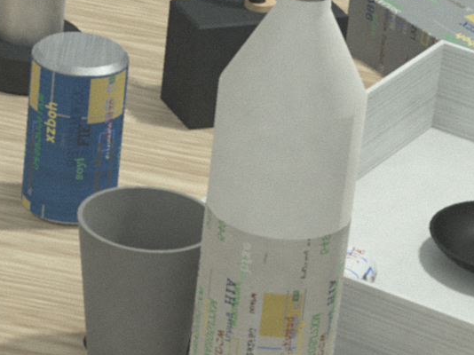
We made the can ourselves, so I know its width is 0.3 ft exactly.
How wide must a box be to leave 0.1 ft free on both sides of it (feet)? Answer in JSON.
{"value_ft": 0.5}

